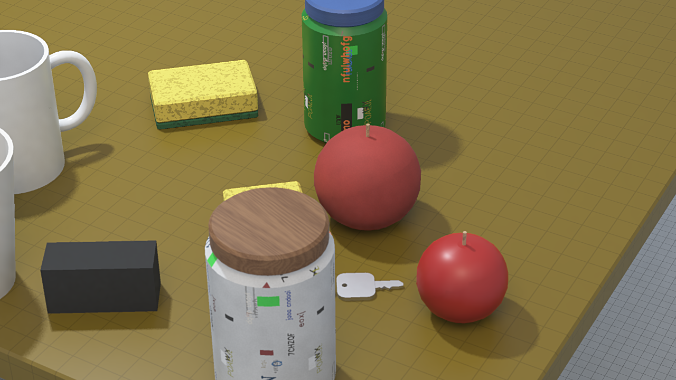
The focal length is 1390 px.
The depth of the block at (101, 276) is 0.941 m.
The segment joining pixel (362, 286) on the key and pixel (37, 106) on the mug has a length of 0.285 m.
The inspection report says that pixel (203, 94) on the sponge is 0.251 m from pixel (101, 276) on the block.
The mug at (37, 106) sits 1.057 m from the camera.
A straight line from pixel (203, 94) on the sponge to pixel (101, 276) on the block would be 0.251 m long.
